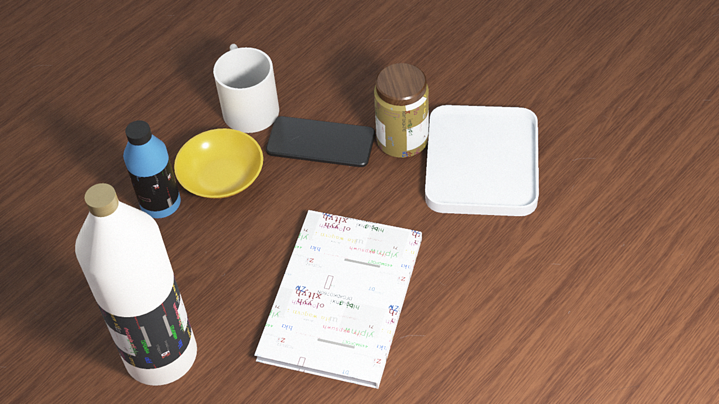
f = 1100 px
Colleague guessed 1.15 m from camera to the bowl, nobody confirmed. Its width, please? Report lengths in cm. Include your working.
Depth ≈ 146.6 cm
Edge pixels: (174, 170), (262, 156)
Size in pixels = sqrt((262 - 174)^2 + (170 - 156)^2) = 89 px
Actual size = depth * size in pixels / focal length = 146.6 * 89 / 1100 = 11.9 cm
